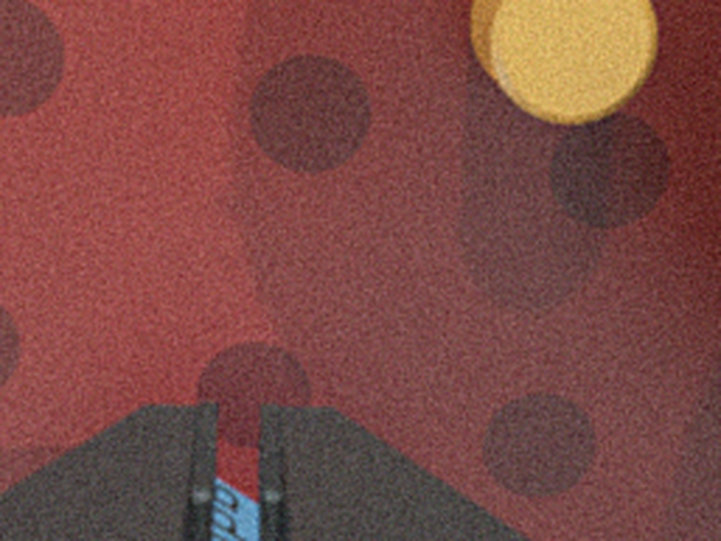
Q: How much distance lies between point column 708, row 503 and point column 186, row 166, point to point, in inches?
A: 4.4 in.
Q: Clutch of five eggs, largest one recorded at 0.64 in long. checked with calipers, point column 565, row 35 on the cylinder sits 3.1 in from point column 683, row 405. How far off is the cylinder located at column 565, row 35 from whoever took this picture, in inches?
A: 6.9 in.
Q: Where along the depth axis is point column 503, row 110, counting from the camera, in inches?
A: 8 in.
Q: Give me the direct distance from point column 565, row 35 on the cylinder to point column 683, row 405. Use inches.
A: 3.1 in.
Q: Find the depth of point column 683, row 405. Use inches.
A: 8.7 in.
